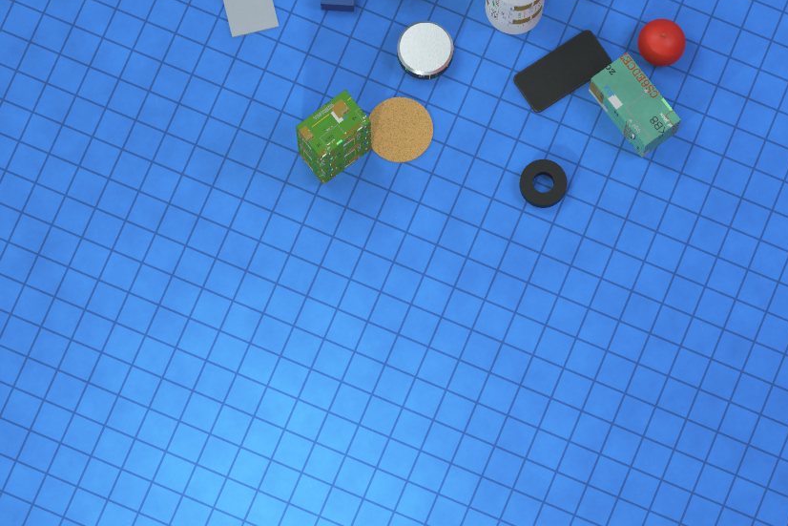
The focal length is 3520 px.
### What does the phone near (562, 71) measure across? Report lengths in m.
0.07 m

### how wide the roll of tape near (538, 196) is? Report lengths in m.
0.07 m

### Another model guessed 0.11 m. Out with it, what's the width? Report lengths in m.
0.07 m

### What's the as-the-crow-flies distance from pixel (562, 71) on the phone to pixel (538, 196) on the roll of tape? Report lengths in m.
0.2 m

